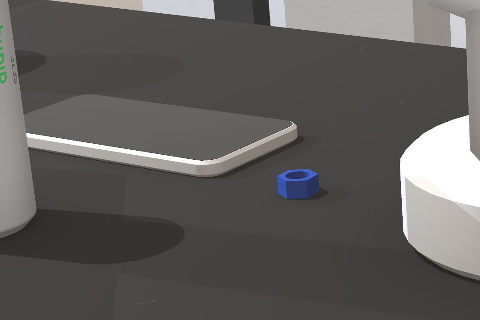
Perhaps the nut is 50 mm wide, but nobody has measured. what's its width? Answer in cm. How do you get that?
Distance ≈ 66.7 cm
Edges: (277, 185), (318, 183)
Apparent size = √((318 - 277)² + (185 - 183)²) = 41 px
Focal length ≈ 1500 px
Real size = distance × apparent size / focal length = 66.7 × 41 / 1500 = 1.8 cm
